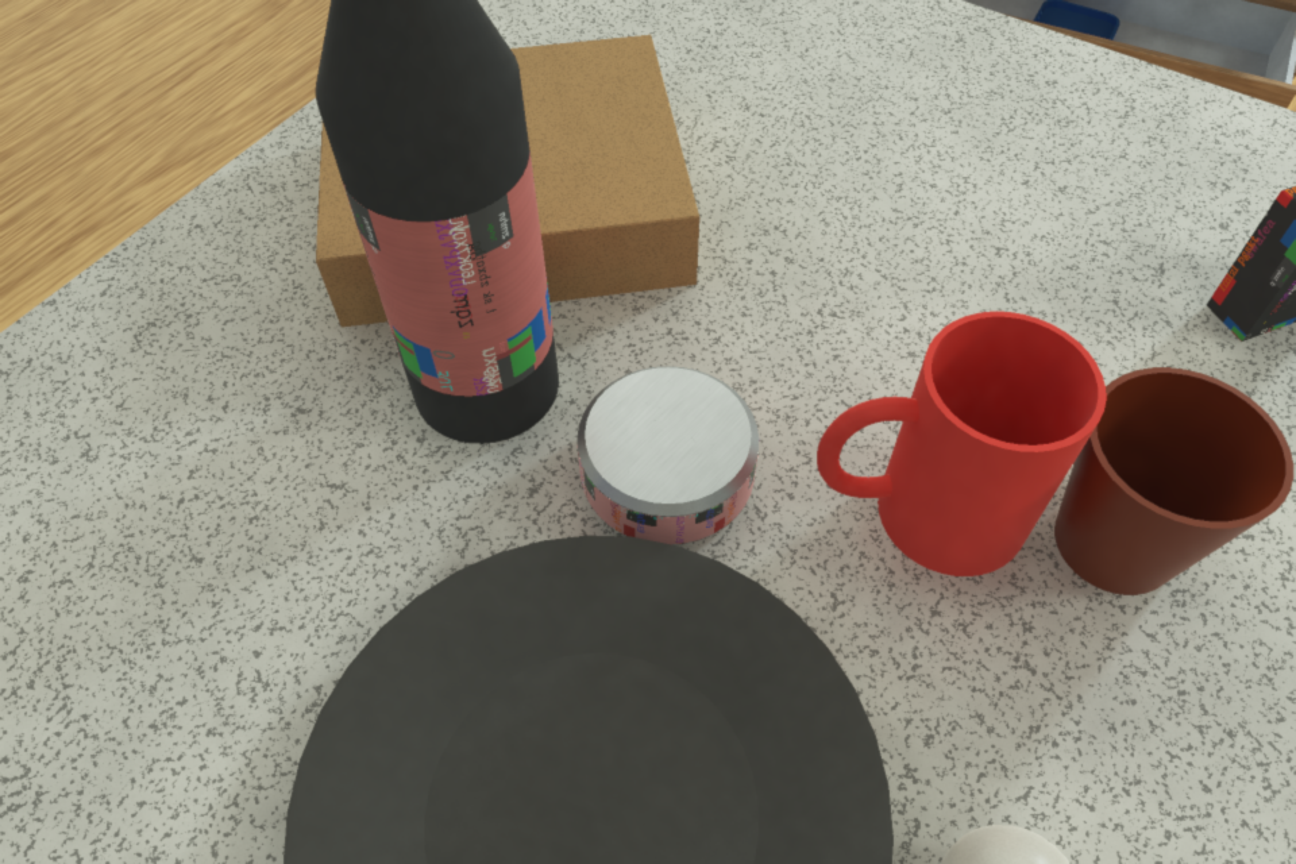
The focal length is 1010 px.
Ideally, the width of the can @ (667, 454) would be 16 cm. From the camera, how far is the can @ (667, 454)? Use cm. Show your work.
Real span ≈ 8.3 cm
Endpoints: (576, 439), (755, 469)
Apparent span = √((755 − 576)² + (469 − 439)²) = 181 px
Depth = focal length × real span / apparent span = 1010 × 8.3 / 181 = 46.3 cm
